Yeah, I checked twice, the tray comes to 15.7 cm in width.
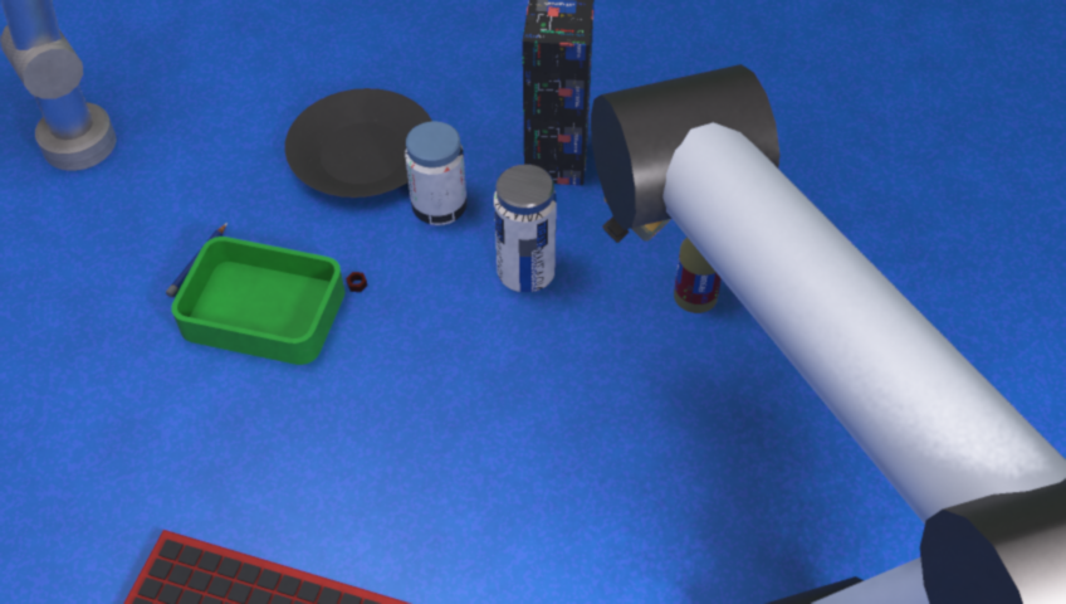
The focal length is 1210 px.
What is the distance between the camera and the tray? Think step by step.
Actual span ≈ 15.7 cm (from the question)
Opposite edges: (183, 283), (335, 315)
Span in the image = sqrt((335 - 183)^2 + (315 - 283)^2) = 155 px
Distance = focal length * actual span / span in the image = 1210 * 15.7 / 155 = 122.6 cm
